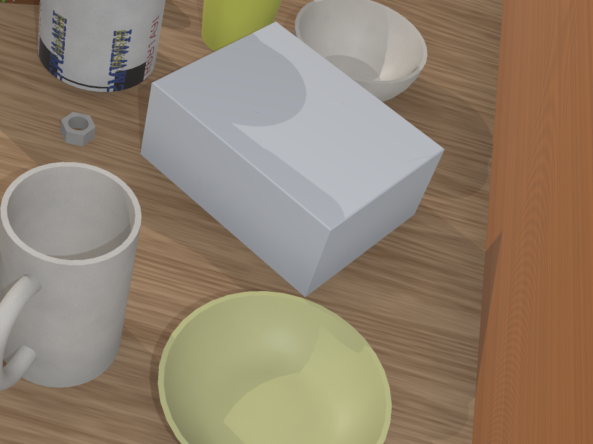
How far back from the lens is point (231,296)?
0.565 meters

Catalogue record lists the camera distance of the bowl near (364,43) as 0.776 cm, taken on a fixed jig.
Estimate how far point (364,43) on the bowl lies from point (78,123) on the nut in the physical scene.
0.234 meters

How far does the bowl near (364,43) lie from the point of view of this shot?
That 0.776 cm doesn't fit this picture. I'd estimate 0.776 meters.

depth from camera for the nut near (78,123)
0.664 meters

